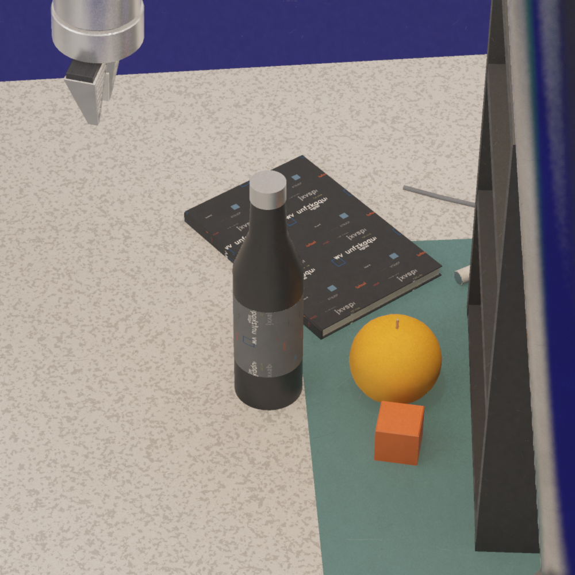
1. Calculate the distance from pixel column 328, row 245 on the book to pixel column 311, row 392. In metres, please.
Around 0.19 metres.
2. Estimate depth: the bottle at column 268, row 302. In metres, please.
It's about 1.78 metres away.
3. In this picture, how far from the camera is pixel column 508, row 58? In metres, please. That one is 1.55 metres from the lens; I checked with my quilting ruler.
The depth is 1.55 metres.
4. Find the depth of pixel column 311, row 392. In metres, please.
That's 1.89 metres.
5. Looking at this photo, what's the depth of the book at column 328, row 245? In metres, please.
Depth: 2.02 metres.
